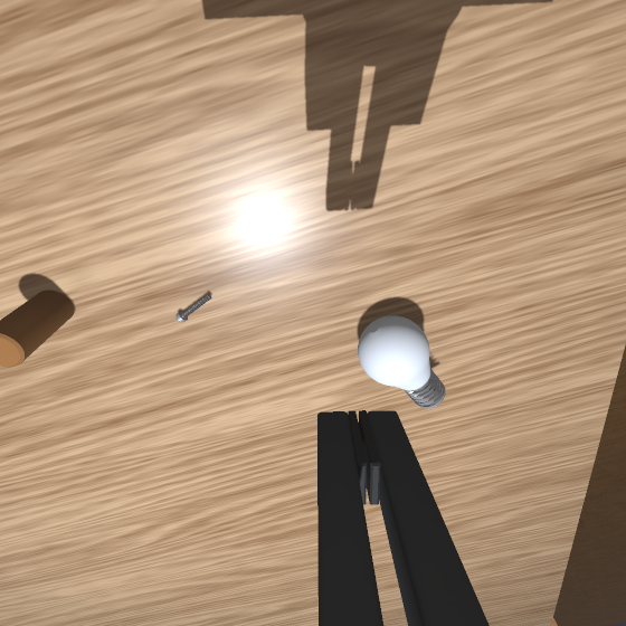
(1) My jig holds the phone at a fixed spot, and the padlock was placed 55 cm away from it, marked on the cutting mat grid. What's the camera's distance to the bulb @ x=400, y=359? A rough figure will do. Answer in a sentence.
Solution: Along the camera's viewing axis, the bulb @ x=400, y=359 is 20 cm out.
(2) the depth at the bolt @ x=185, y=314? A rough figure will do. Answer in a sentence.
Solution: The range from the camera to the bolt @ x=185, y=314 is 22 cm.
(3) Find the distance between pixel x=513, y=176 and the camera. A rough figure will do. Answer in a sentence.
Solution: The distance between the lens and pixel x=513, y=176 is 20 cm.
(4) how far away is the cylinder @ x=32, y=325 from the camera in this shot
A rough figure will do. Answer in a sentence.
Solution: The cylinder @ x=32, y=325 has a depth from the camera of 19 cm.
